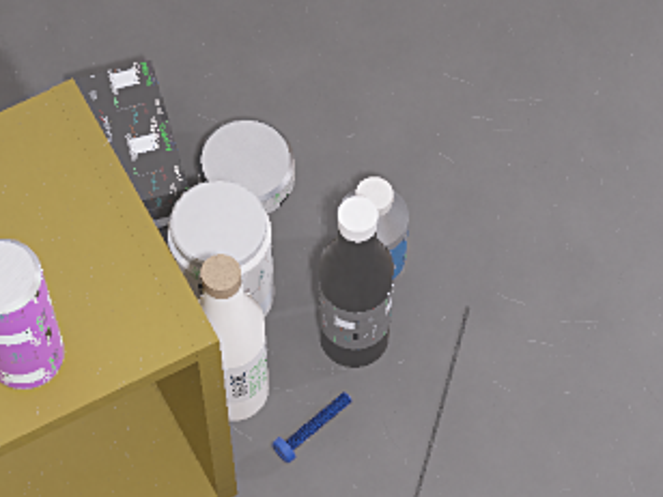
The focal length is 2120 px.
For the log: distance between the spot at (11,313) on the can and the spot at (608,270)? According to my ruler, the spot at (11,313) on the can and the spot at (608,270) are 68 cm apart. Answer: 68 cm
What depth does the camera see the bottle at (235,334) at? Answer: approximately 165 cm
